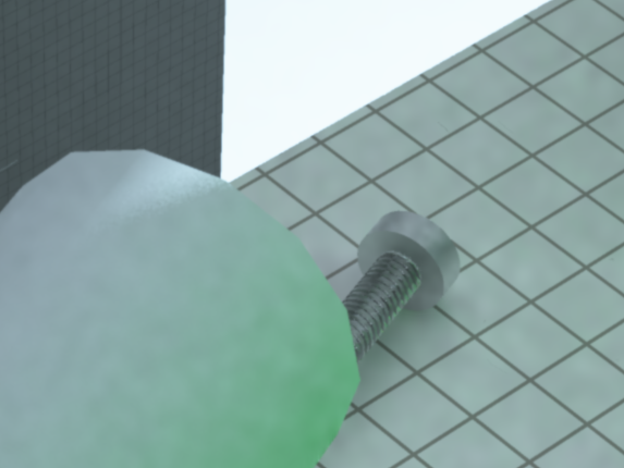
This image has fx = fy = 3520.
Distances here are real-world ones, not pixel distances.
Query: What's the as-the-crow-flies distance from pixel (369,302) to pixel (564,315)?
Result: approx. 0.3 ft
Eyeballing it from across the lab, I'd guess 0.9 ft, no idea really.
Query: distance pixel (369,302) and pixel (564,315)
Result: approx. 0.3 ft
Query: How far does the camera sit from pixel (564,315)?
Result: approx. 4.5 ft
